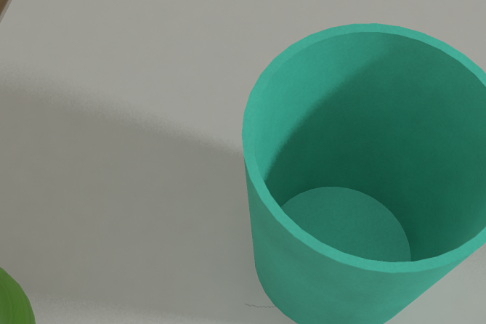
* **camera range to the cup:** 40.1cm.
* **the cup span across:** 8.7cm.
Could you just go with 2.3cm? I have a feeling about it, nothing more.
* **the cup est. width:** 8.7cm.
